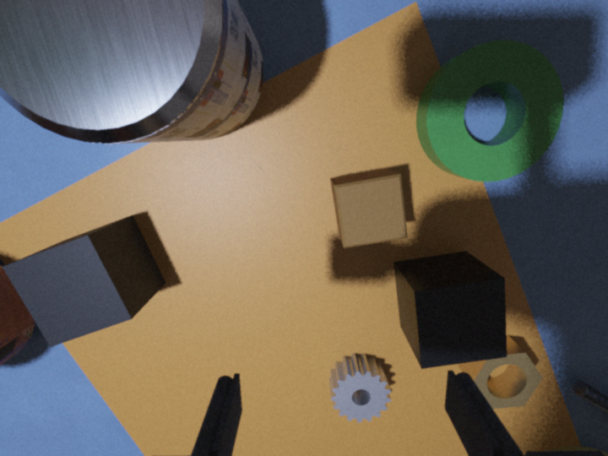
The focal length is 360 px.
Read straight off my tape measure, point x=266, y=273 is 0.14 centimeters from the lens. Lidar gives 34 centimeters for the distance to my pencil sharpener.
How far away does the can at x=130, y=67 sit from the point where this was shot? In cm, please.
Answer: 10 centimeters.
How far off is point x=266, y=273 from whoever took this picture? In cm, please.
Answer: About 23 centimeters, going by the photo. Is 0.14 centimeters a typo?
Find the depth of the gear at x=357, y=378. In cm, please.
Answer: 23 centimeters.
